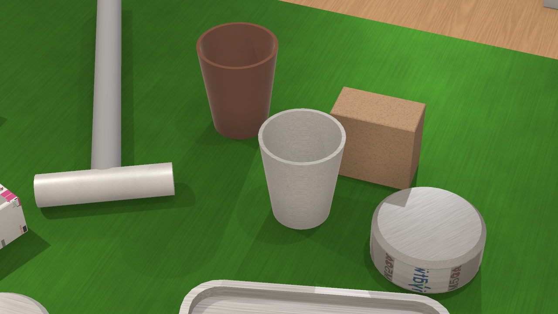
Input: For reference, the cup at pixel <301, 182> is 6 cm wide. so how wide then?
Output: 6 cm
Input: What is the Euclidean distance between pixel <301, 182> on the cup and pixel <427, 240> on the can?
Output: 10.4 cm
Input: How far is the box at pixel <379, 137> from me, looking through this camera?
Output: 75.9 cm
